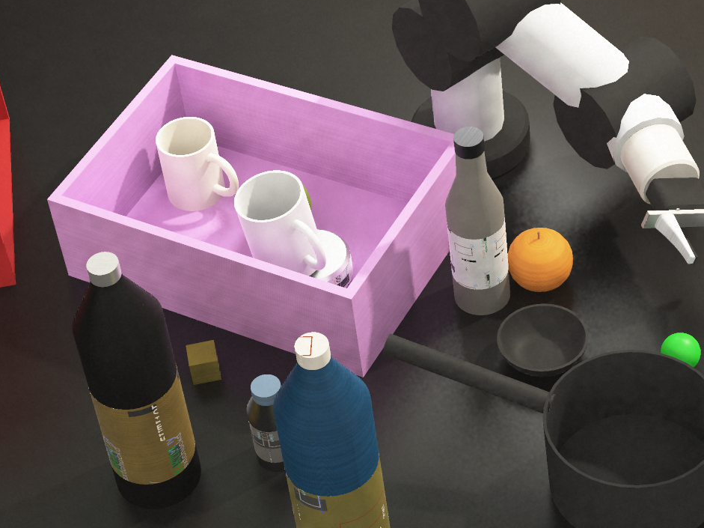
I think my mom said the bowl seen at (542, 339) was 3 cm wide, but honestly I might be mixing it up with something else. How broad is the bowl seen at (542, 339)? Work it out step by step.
Distance ≈ 216.5 cm
Edges: (497, 340), (587, 340)
Apparent span = 587 - 497 = 90 px
Focal length ≈ 2090 px
Physical span = distance * apparent span / focal length = 216.5 * 90 / 2090 = 9.3 cm
